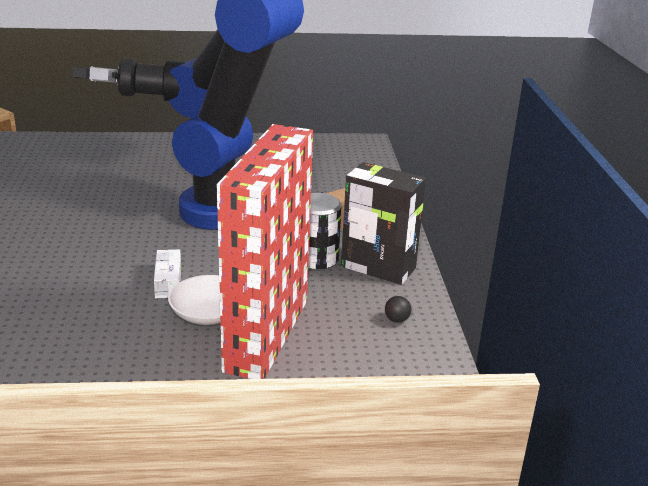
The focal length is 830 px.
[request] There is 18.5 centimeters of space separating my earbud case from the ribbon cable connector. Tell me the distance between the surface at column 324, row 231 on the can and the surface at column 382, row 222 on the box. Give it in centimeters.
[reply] Approx. 9.4 centimeters.
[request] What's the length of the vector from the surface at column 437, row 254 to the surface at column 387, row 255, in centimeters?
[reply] Approx. 190.4 centimeters.
